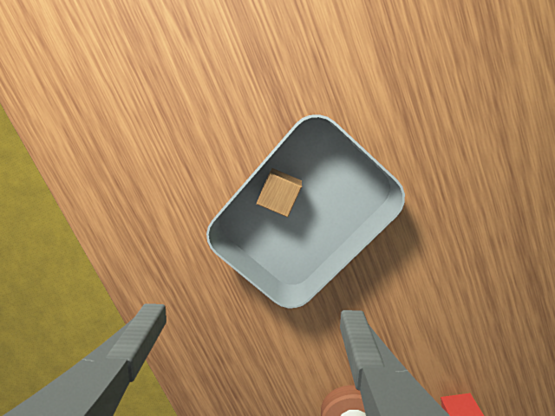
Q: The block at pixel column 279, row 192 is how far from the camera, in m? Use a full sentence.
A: In camera coordinates, the block at pixel column 279, row 192 has a depth of 0.386 m.
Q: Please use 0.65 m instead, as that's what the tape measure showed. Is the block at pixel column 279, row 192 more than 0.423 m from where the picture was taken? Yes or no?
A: yes
